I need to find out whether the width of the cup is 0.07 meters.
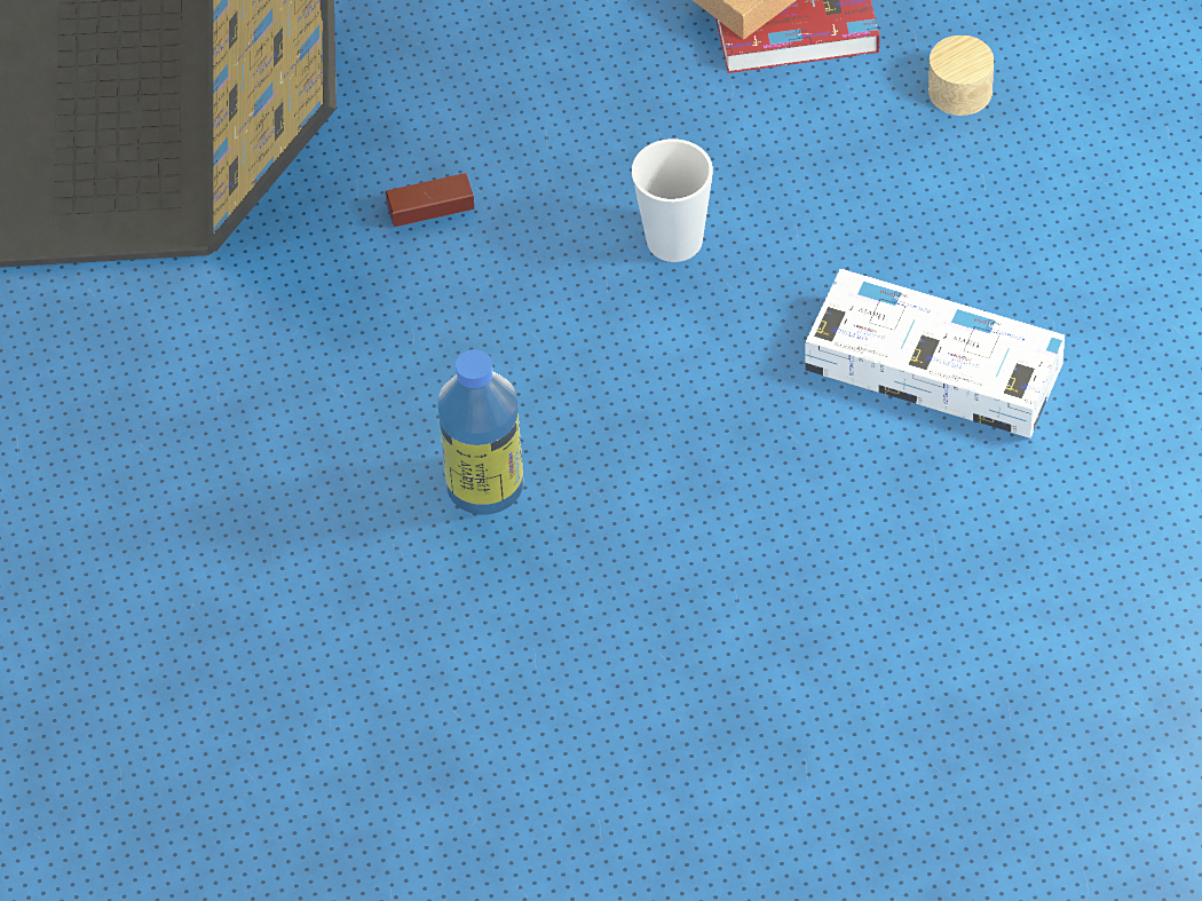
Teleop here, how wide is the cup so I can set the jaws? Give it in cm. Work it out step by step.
Depth ~ 408.7 cm
Edge pixels: (636, 195), (707, 204)
Apparent span = sqrt((707 - 636)**2 + (204 - 195)**2) = 72 px
Focal length ~ 4740 px
Actual span = depth * apparent span / focal length = 408.7 * 72 / 4740 = 6.2 cm
